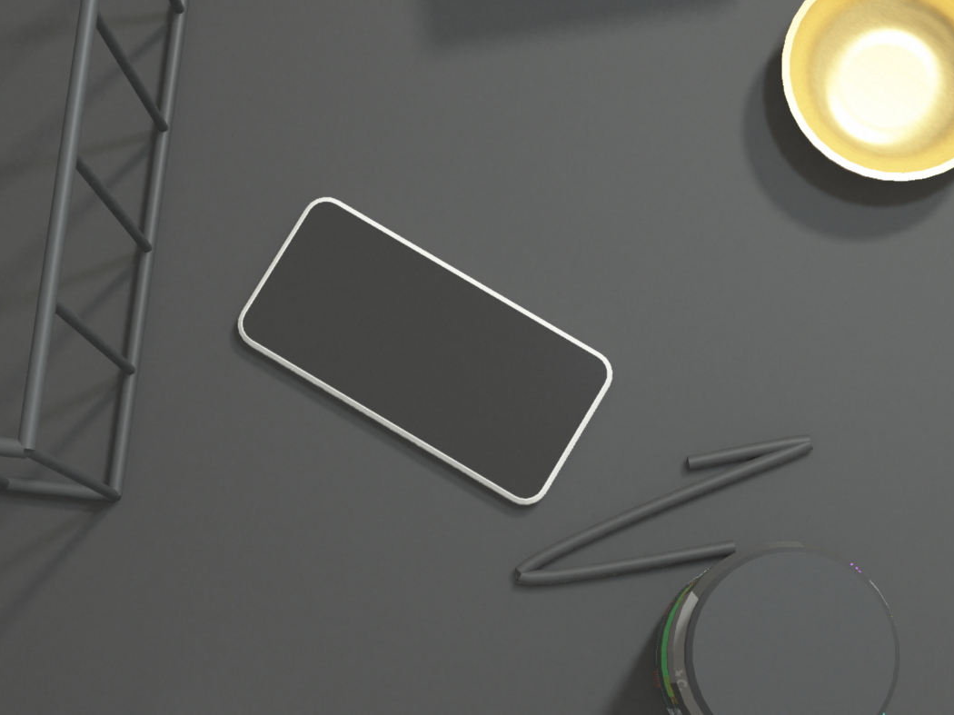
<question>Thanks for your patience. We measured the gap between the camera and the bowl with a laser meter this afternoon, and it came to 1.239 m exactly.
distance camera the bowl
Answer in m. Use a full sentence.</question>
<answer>The depth of the bowl is 1.239 m.</answer>
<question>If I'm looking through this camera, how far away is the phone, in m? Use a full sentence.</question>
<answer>The camera sees the phone at a depth of 1.211 m.</answer>
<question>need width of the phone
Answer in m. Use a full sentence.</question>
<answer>The true width of the phone is 0.095 m.</answer>
